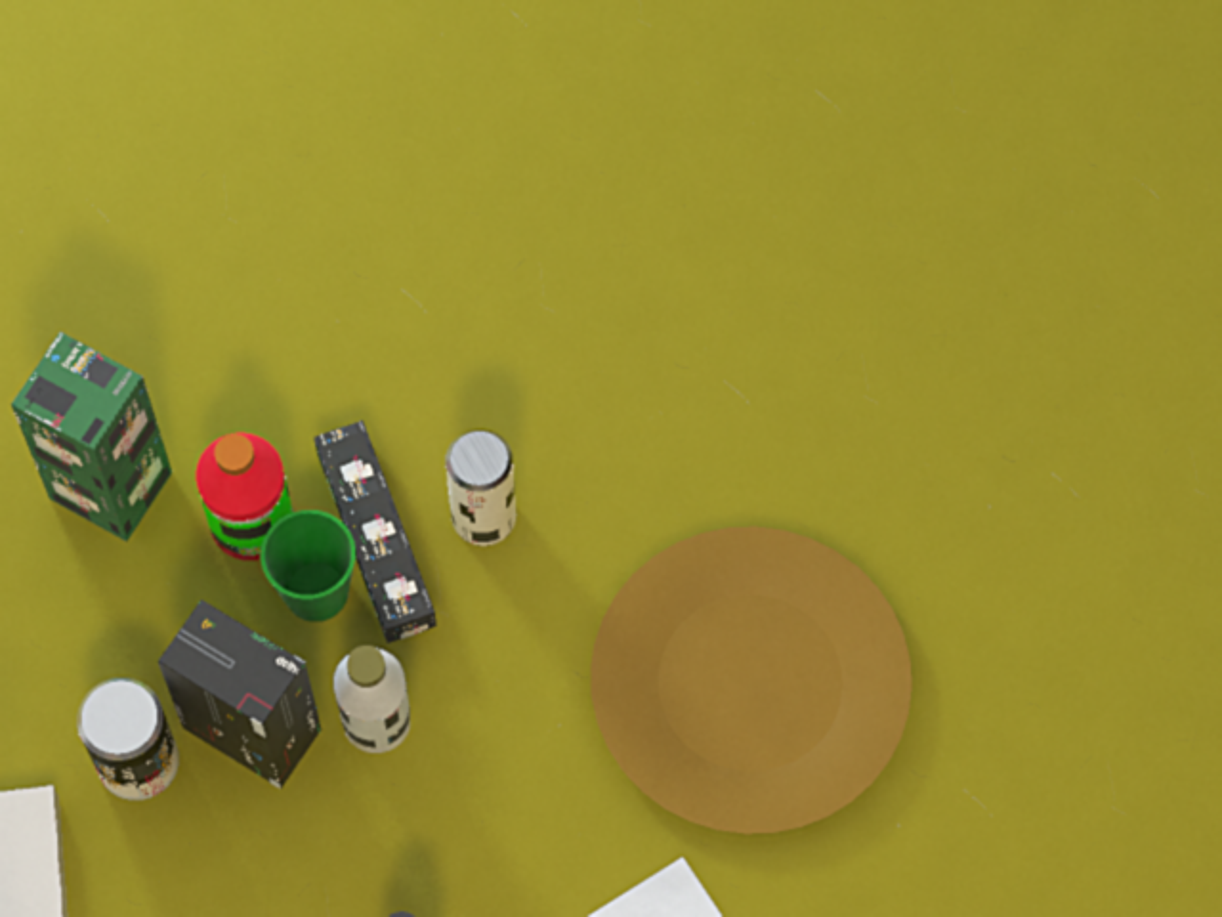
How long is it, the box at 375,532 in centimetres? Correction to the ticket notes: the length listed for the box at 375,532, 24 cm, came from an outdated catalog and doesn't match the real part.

close to 18 cm

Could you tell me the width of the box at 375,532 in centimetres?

The box at 375,532: about 4 cm.

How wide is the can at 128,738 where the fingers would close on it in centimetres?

6 cm or so.

